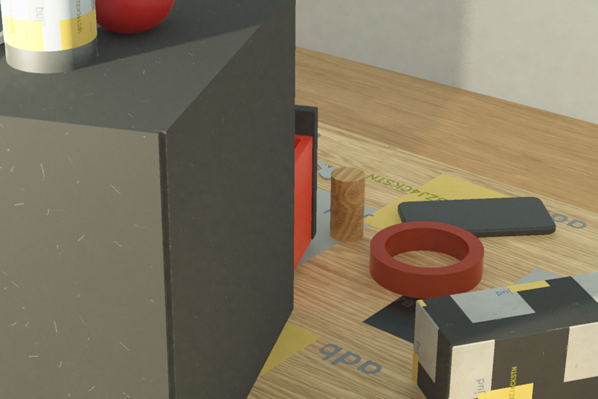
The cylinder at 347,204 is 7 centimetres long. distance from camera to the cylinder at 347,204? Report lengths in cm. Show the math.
Actual size = 7.0 cm, as given
Opposite edges: (346, 241), (348, 167)
Size in pixels = sqrt((348 - 346)^2 + (241 - 167)^2) = 74 px
Focal length: about 1360 px
Distance from the camera = focal length * actual size / size in pixels = 1360 * 7.0 / 74 = 128.6 cm
